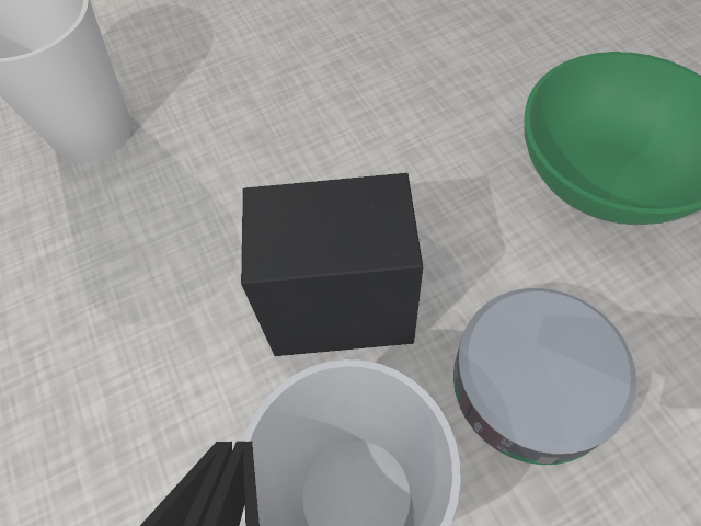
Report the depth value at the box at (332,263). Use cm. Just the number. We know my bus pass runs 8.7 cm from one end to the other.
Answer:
25.1
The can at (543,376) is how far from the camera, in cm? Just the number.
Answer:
27.7
